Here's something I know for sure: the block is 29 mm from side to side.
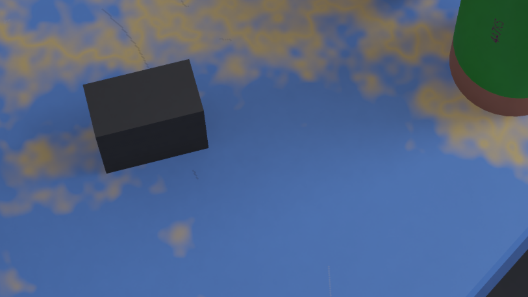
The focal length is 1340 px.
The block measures 29 mm across.
